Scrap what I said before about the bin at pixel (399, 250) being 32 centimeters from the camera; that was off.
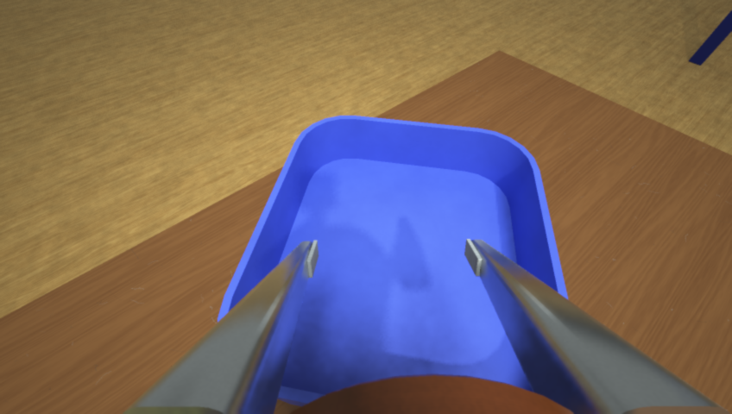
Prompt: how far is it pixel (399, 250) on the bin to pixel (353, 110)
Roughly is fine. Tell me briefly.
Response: The distance from pixel (399, 250) on the bin to pixel (353, 110) is 136 centimeters.

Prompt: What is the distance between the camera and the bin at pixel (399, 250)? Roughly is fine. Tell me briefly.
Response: The depth of the bin at pixel (399, 250) is 28 centimeters.

